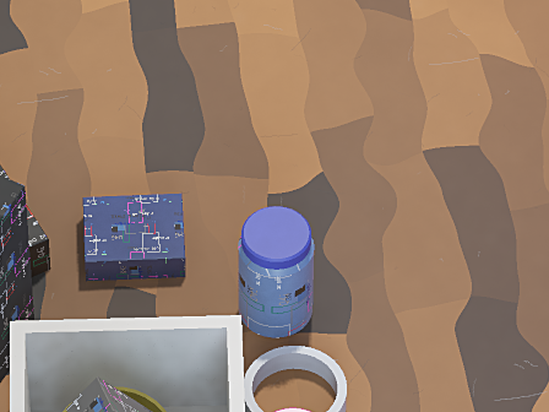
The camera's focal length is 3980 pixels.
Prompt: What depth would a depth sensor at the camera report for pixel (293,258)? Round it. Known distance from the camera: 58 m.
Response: 58 m can't be right. It looks like about 3.5 m.

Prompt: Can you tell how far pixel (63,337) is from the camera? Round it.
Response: 3.4 m

